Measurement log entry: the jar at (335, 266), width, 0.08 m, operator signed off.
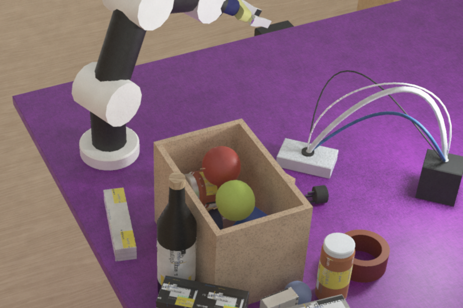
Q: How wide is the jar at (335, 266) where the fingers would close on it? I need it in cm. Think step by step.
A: Real size ≈ 8.0 cm, as given
So the width is 8.0 cm.
